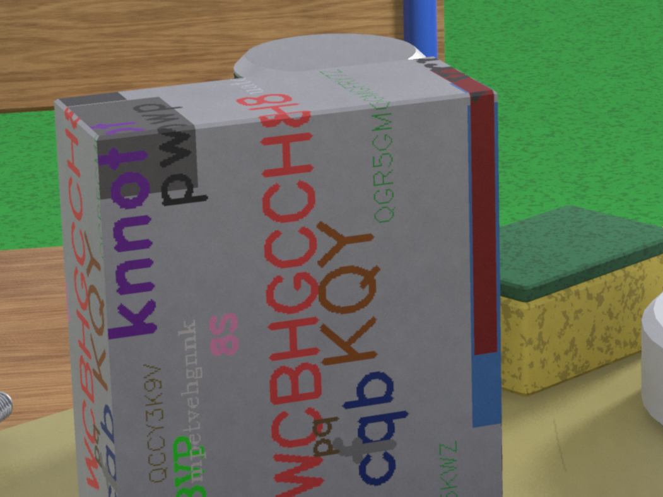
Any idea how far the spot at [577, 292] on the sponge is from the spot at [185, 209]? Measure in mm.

370

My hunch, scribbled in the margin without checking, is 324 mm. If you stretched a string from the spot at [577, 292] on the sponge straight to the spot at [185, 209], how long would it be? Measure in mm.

370

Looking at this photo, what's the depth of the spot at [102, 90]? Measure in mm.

2190

